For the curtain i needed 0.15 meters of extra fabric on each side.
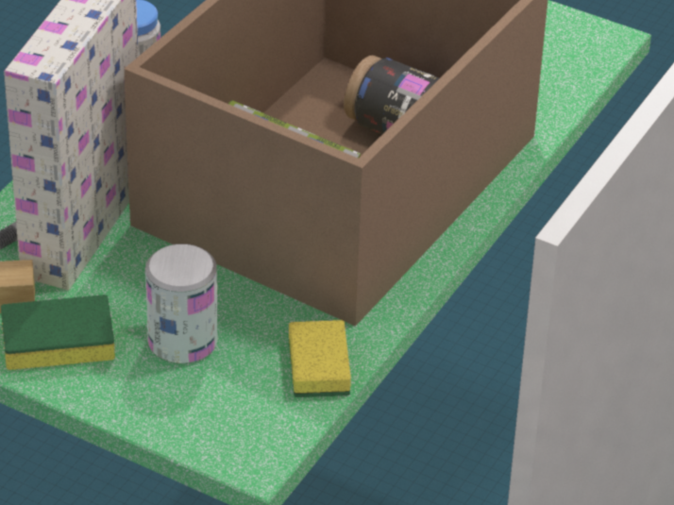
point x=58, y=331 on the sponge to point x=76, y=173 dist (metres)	0.17
